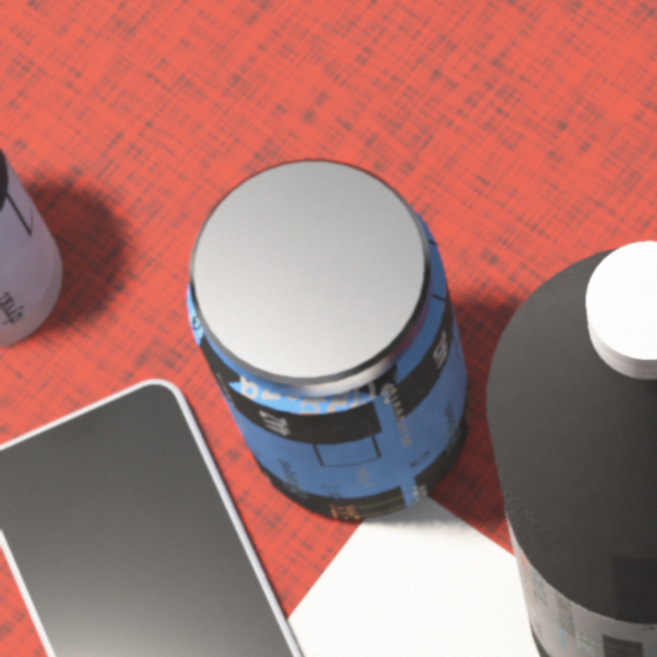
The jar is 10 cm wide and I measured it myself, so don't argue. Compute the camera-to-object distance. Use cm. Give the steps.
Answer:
Real size = 10.0 cm, as given
Edges: (221, 392), (447, 283)
Apparent size = sqrt((447 - 221)^2 + (392 - 283)^2) = 251 px
Focal length: about 2900 px
Depth = focal length * real size / apparent size = 2900 * 10.0 / 251 = 115.5 cm
